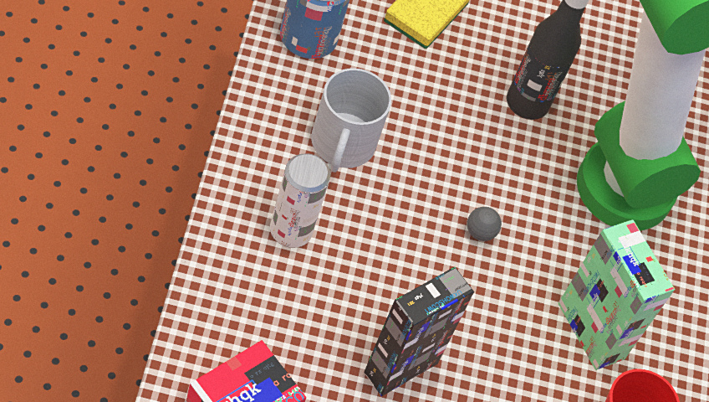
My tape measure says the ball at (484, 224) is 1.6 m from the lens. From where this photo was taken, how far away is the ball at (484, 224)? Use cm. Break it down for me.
Distance from the camera ≈ 160.0 cm (as stated)
No estimate is needed, so the answer is 160.0 cm.
